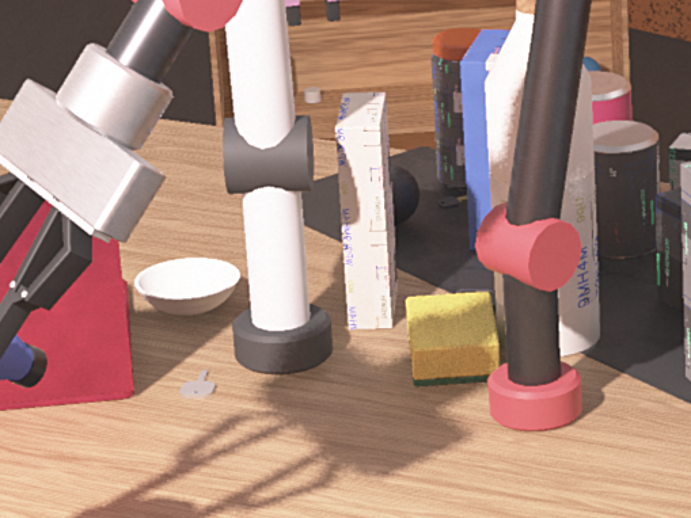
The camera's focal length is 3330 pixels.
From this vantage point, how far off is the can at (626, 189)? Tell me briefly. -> Approximately 2.96 m.
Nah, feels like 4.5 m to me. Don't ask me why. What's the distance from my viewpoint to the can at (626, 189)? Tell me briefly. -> Around 2.96 m.
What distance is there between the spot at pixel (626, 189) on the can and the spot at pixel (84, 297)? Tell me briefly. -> Somewhere around 0.53 m.
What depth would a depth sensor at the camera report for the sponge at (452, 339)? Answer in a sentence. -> It's roughly 2.77 m from the lens.
